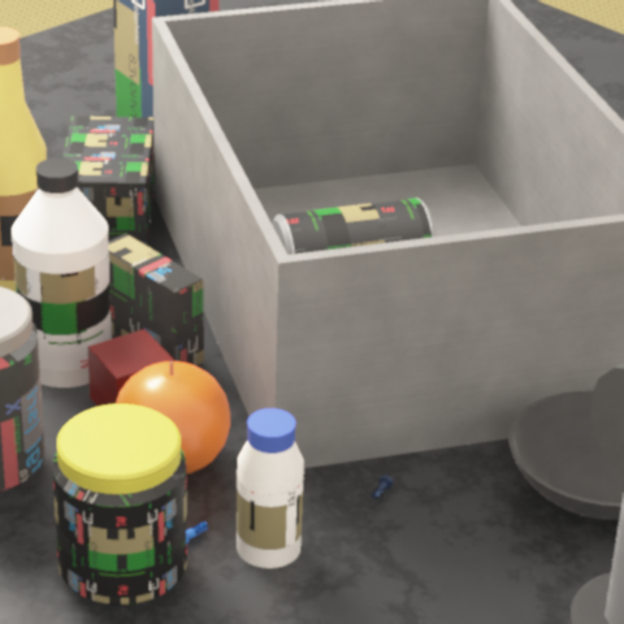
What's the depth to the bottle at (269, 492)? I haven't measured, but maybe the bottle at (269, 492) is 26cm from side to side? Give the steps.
True size ≈ 4.1 cm
Opposite edges: (237, 487), (302, 489)
Size in the image = √((302 − 237)² + (489 − 487)²) = 65 px
Focal length ≈ 1830 px
Distance = focal length × true size / size in the image = 1830 × 4.1 / 65 = 115.4 cm
